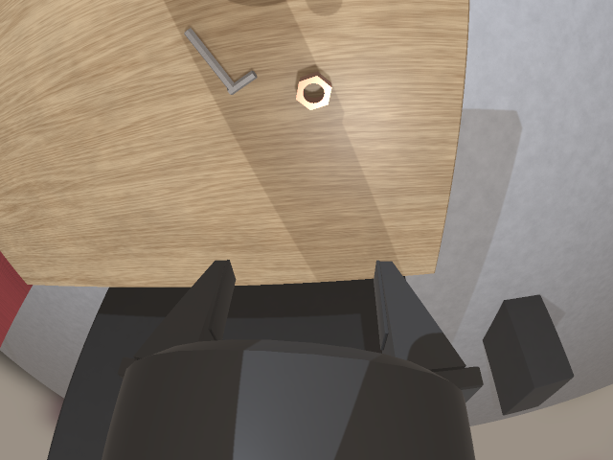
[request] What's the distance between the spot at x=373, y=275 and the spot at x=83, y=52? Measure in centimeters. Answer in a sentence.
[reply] That's roughly 40 cm.
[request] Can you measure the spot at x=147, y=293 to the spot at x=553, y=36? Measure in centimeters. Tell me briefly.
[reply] Around 133 cm, point to point.
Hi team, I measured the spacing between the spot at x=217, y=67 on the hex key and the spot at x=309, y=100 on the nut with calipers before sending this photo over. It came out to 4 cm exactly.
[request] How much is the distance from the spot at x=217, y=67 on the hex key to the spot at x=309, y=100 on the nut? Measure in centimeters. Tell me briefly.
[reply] Straight line: 4 cm.
